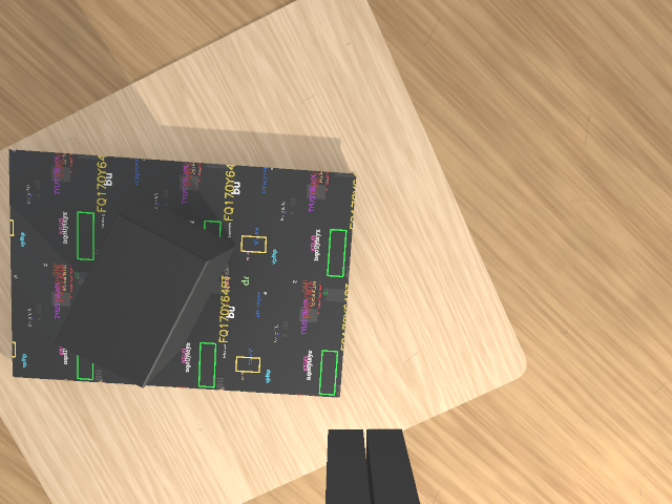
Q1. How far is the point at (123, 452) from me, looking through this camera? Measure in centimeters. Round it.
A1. 33 cm.

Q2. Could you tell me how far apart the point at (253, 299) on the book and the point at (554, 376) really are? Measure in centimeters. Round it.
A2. 21 cm.

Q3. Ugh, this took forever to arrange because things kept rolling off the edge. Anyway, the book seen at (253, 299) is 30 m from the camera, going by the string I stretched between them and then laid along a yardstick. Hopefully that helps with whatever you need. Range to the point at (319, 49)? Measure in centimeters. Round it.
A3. 30 cm.

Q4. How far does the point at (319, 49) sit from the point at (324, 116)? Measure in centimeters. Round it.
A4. 4 cm.

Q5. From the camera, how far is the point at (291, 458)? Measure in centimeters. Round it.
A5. 33 cm.

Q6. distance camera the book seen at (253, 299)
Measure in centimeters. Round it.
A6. Roughly 30 cm. The 30 m figure must have the wrong number or unit.

